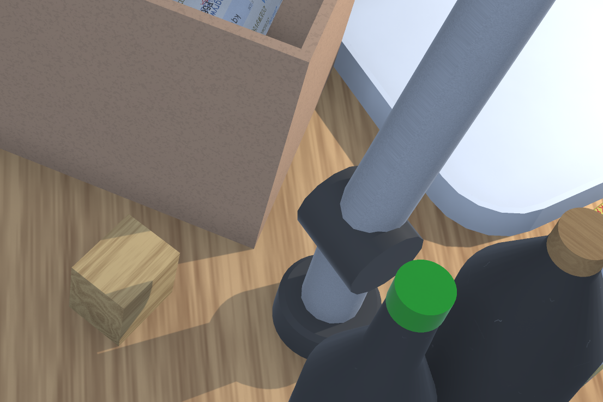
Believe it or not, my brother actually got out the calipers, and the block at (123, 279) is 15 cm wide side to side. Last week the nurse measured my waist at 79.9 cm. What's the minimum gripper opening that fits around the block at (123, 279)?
15 cm

